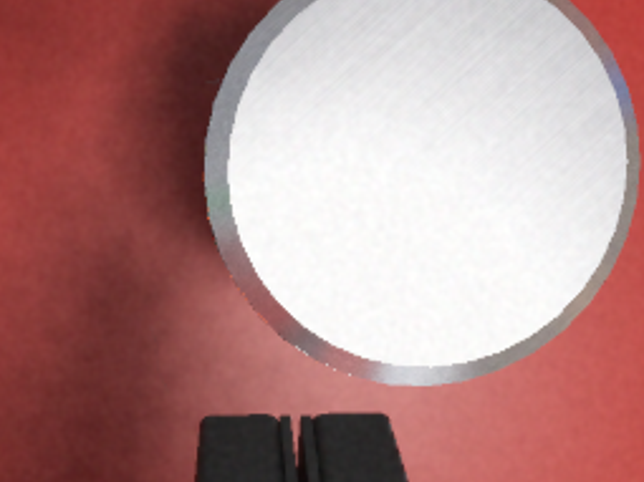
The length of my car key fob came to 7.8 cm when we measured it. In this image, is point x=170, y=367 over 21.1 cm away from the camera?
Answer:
Yes
